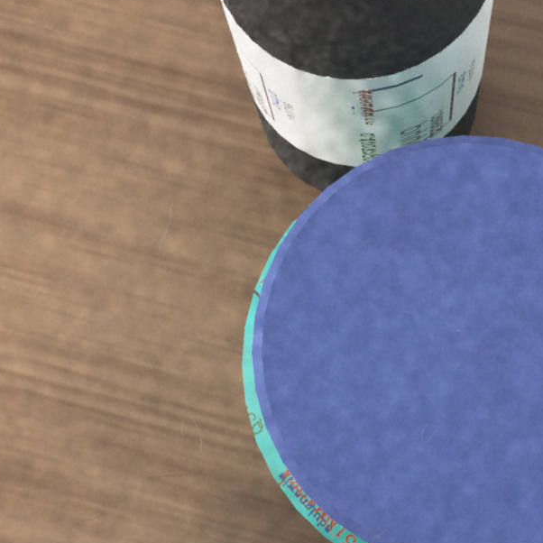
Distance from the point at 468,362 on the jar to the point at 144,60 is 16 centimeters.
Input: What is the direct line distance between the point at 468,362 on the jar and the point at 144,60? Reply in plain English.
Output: In the real scene, the point at 468,362 on the jar and the point at 144,60 are separated by 16 centimeters, point to point.
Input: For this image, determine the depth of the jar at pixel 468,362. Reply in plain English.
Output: The camera depth at the jar at pixel 468,362 is 26 centimeters.
